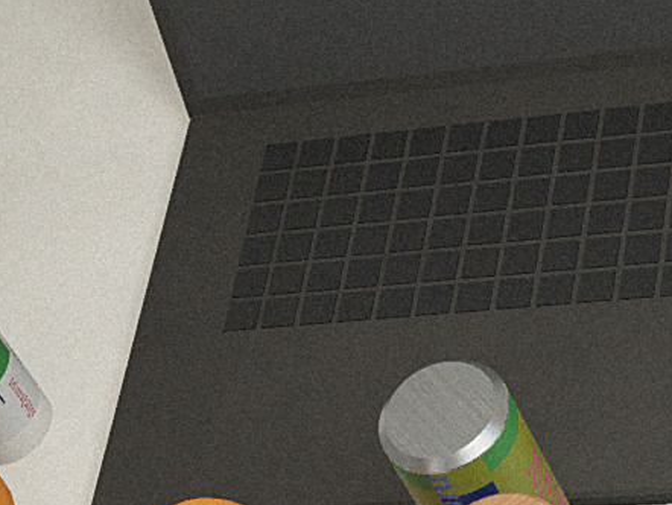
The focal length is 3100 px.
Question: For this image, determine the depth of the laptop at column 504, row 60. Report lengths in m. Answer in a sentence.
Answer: I'd say 1.46 m.

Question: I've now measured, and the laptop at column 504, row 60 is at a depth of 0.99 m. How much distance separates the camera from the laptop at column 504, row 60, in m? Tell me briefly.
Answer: Based on your figure, 0.99 m.

